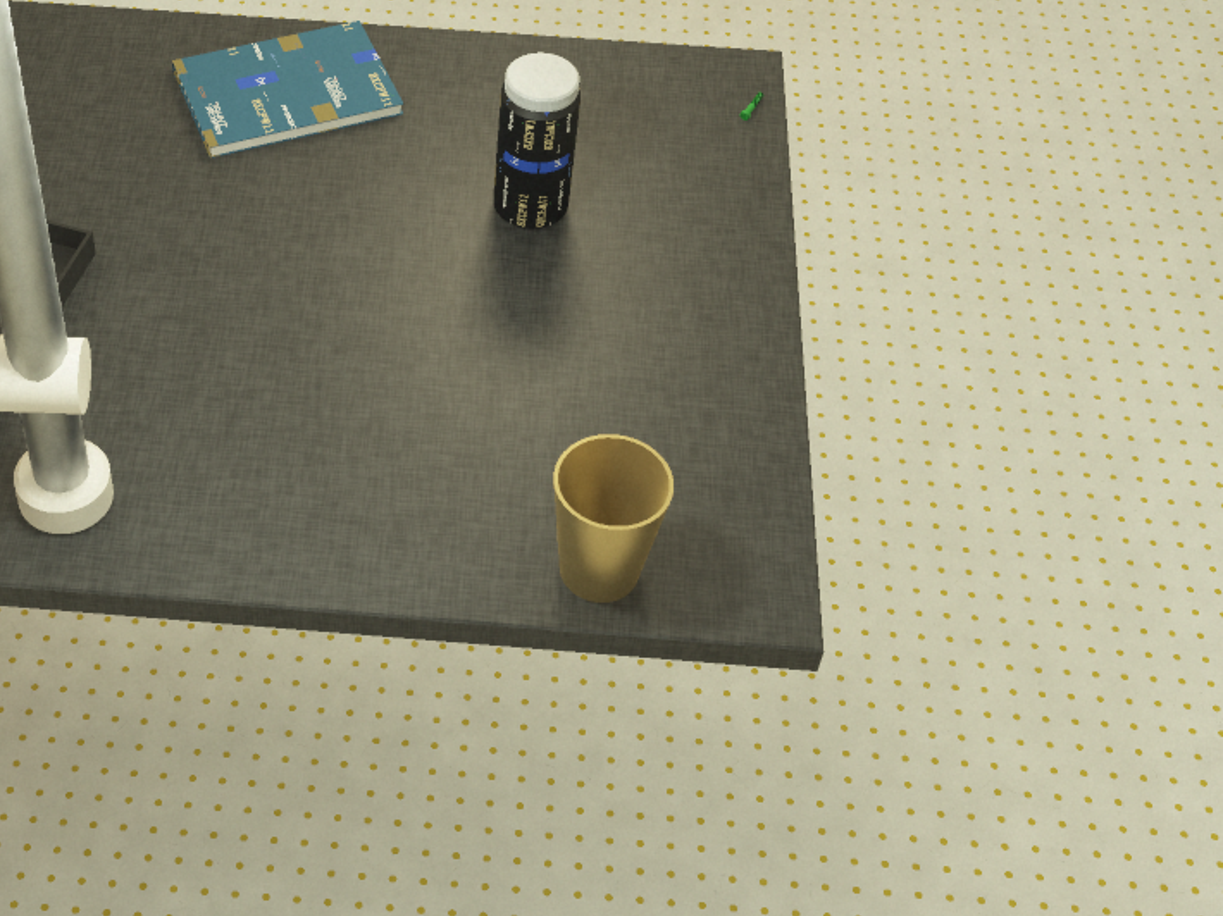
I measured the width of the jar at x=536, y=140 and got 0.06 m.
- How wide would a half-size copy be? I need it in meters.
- 0.03 m.
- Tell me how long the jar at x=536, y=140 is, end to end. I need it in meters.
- ~0.15 m.
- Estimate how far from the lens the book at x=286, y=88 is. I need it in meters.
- ~1.69 m.
